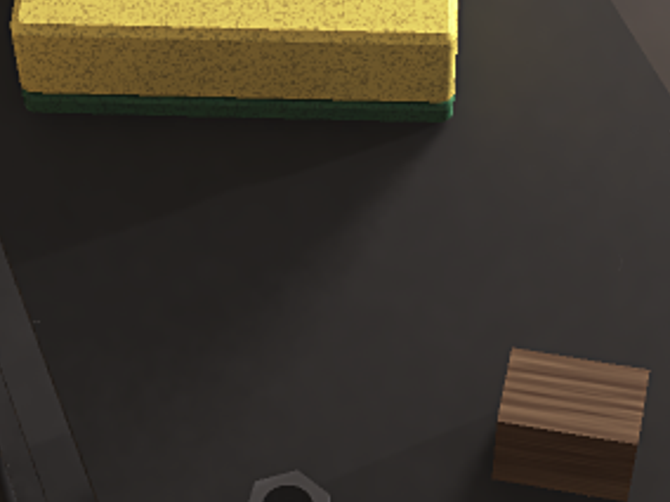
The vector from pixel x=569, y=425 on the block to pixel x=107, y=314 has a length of 11 cm.
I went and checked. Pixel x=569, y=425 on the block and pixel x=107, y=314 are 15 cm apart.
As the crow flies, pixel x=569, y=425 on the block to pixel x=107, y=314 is 15 cm.
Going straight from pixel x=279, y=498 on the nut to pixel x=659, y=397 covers 12 cm.
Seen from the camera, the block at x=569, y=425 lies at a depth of 61 cm.
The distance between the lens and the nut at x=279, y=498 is 62 cm.
